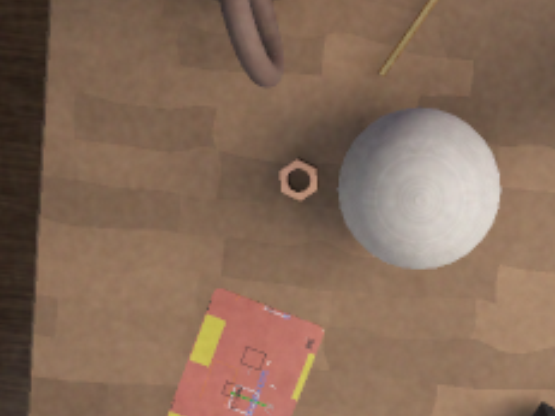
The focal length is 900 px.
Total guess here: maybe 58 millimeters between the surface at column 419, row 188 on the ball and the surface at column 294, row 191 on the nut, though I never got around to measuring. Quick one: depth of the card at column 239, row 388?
426 millimeters
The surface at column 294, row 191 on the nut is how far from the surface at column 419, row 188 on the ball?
80 millimeters
